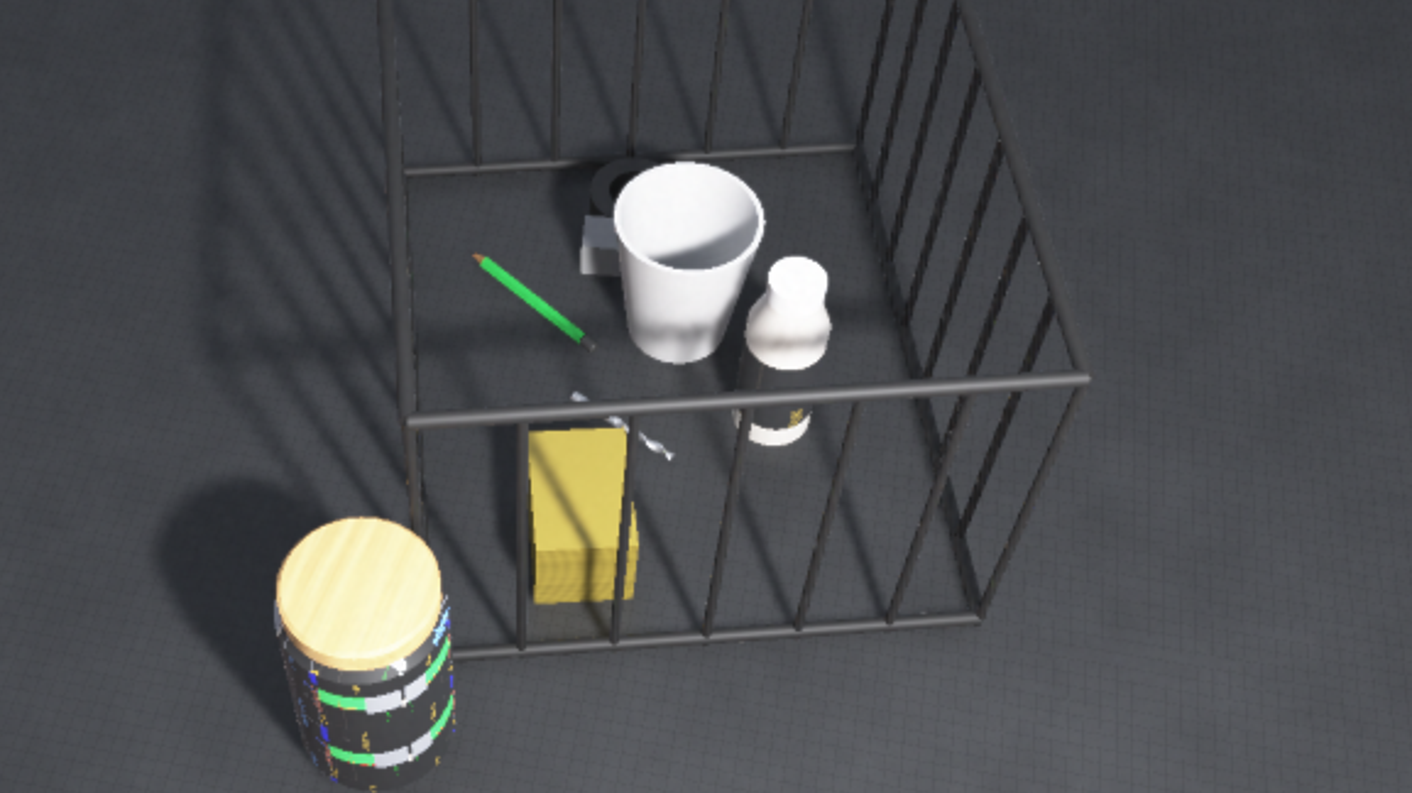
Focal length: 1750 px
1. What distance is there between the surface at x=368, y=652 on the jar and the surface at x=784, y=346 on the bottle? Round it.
12 in.
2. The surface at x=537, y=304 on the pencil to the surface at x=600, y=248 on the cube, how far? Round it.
2 in.
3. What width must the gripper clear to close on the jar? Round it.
3 in.
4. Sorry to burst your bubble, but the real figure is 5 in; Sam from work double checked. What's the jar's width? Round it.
5 in.
